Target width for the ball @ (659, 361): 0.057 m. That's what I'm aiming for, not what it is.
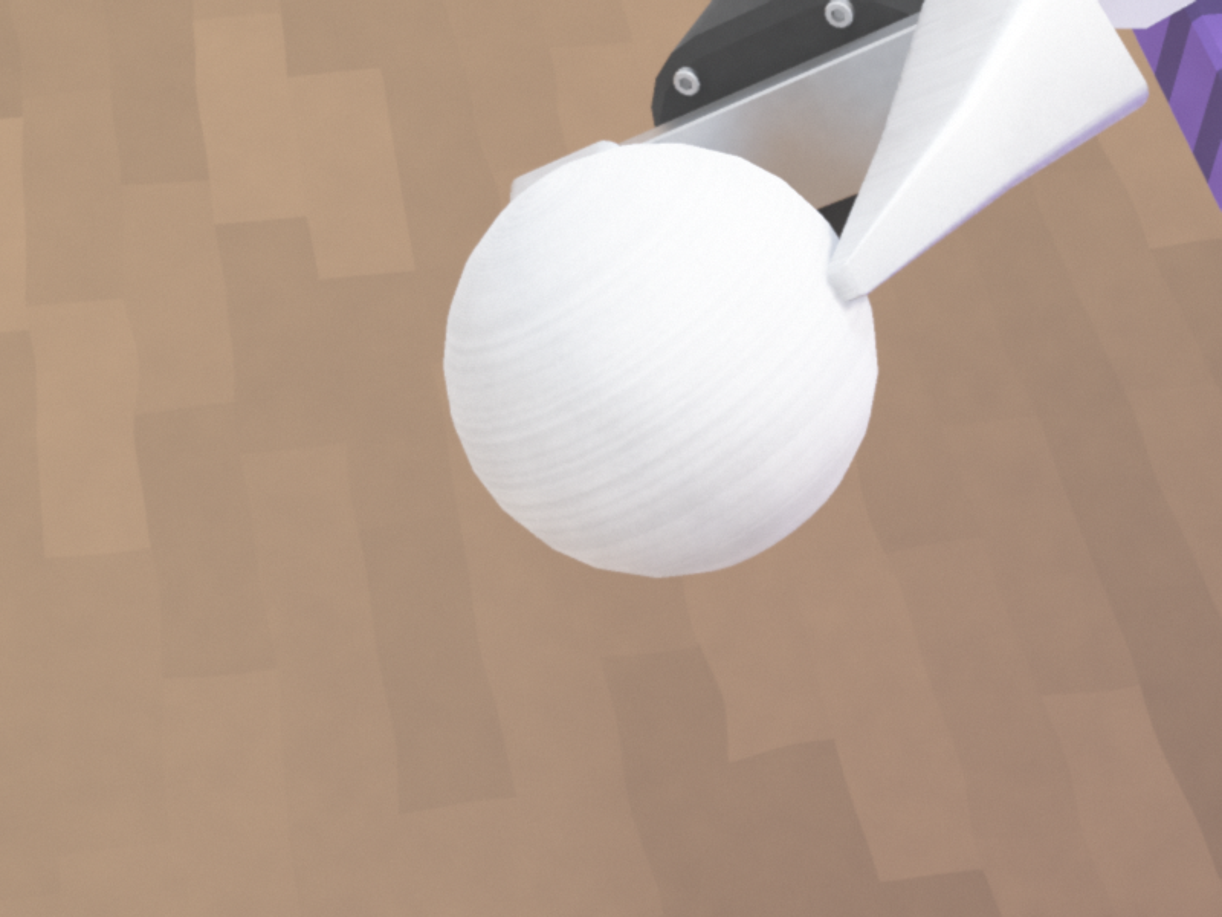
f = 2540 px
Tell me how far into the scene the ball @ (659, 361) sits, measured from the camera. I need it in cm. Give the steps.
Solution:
Actual size ≈ 6.1 cm
Endpoints: (466, 454), (827, 278)
Size in the image = sqrt((827 - 466)^2 + (454 - 278)^2) = 402 px
Distance = focal length * actual size / size in the image = 2540 * 6.1 / 402 = 38.5 cm
